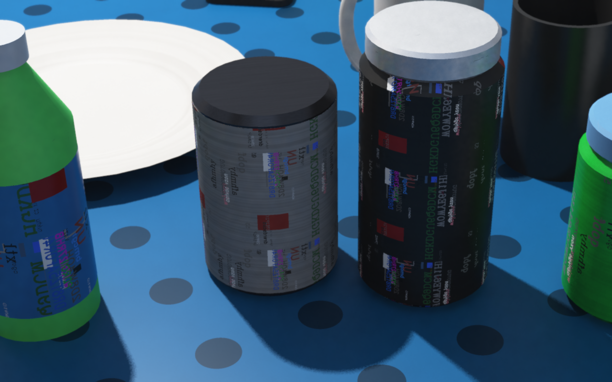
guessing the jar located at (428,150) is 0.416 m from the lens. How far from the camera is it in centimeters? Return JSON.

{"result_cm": 51.8}

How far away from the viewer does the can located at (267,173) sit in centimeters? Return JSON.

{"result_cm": 54.1}

